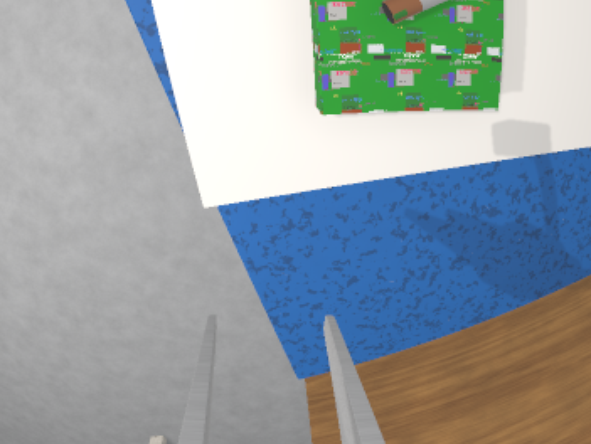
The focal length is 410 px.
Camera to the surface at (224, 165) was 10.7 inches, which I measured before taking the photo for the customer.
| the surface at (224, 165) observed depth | 10.7 inches |
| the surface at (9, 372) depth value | 41.4 inches |
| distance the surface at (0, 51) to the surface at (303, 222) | 28.5 inches |
